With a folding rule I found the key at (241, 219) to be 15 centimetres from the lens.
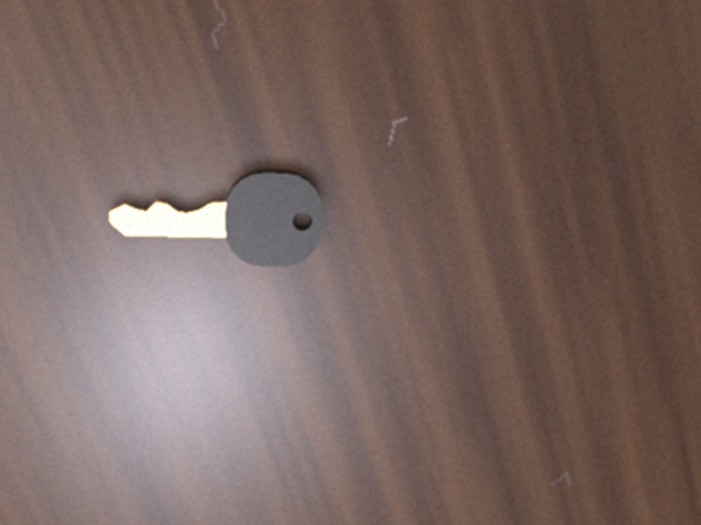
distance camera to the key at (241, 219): 15 centimetres
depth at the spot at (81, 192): 15 centimetres
